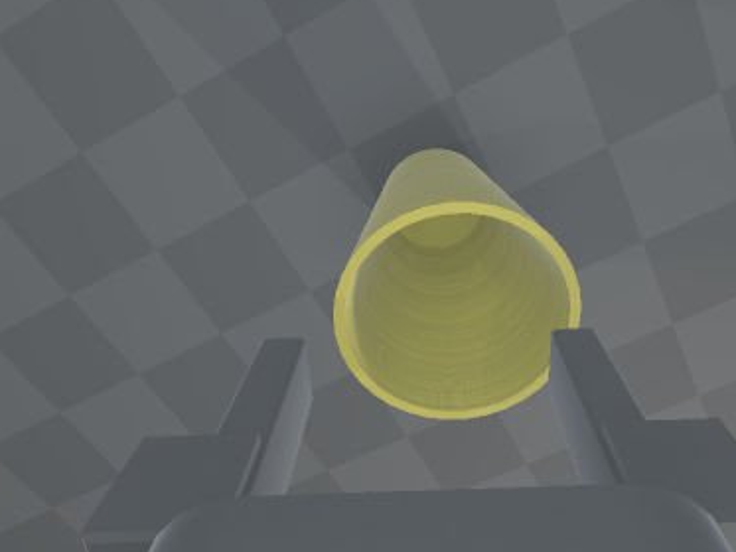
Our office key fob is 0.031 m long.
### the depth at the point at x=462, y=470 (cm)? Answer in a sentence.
I'd estimate 32cm.

